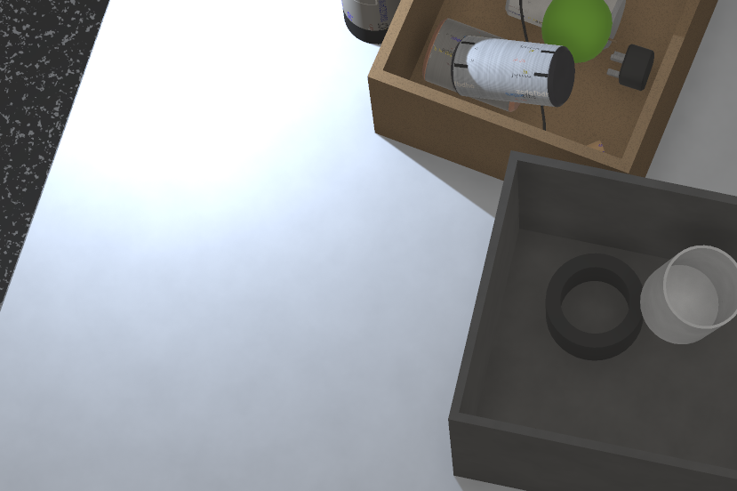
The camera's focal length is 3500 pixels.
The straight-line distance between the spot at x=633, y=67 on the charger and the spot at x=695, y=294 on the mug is 1 foot.
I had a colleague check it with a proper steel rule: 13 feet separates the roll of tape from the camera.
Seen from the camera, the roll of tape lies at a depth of 13 feet.
